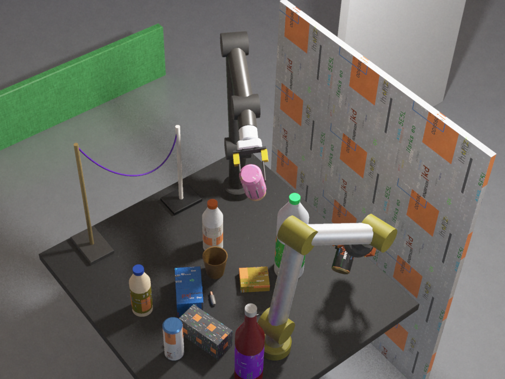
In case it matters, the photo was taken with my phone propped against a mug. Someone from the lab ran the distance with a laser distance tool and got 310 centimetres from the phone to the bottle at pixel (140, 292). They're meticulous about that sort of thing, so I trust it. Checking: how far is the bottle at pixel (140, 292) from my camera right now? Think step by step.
Distance from the camera ≈ 310.0 cm (given)
There's nothing to calculate: the depth is 310.0 cm.
